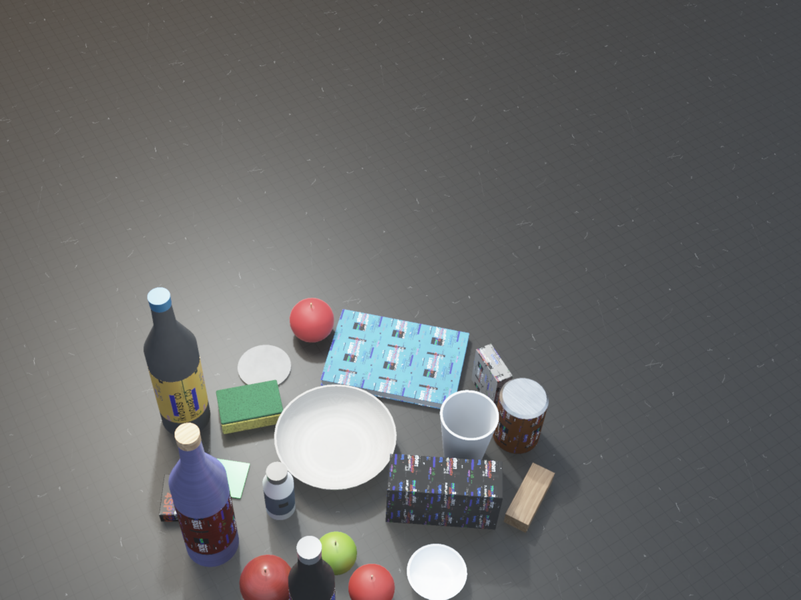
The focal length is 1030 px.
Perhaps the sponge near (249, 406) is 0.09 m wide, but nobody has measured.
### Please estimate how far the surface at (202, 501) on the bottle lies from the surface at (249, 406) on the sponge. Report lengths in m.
Between the surface at (202, 501) on the bottle and the surface at (249, 406) on the sponge, the distance is 0.29 m.

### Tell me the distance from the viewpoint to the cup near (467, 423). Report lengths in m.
Seen from the camera, the cup near (467, 423) lies at a depth of 1.59 m.

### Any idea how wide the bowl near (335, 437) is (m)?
Edge to edge, the bowl near (335, 437) spans 0.19 m.

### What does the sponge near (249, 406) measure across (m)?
The width of the sponge near (249, 406) is 0.1 m.

